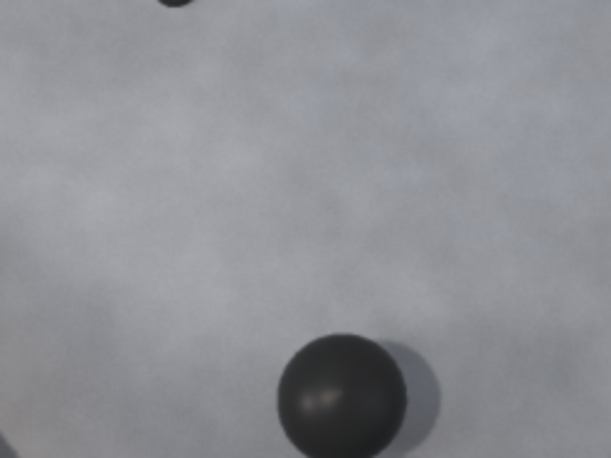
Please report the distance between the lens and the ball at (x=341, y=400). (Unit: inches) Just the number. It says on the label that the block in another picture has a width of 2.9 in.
8.9

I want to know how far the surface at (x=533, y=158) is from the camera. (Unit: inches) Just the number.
11.2

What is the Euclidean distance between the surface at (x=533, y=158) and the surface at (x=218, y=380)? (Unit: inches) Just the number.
4.8

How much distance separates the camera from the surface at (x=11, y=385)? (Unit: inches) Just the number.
10.3

